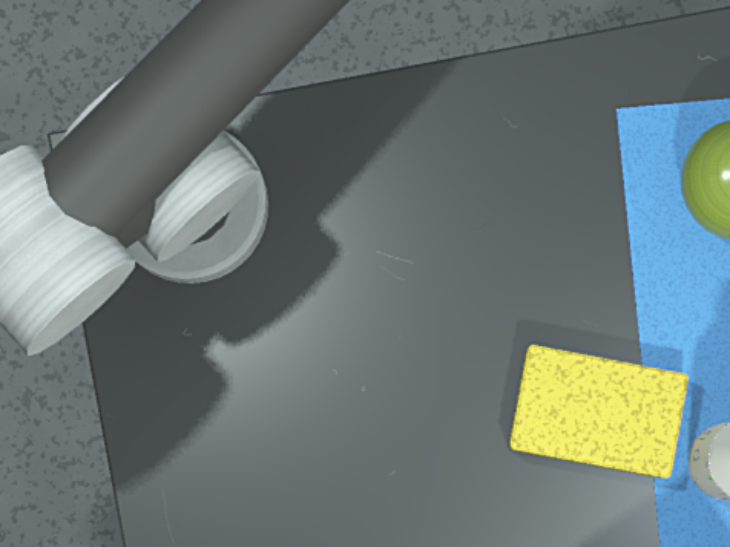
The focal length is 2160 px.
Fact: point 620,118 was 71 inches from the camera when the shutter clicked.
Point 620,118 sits 71 inches from the camera.
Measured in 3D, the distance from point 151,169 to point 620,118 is 19.1 inches.
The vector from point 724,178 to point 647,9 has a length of 38.3 inches.
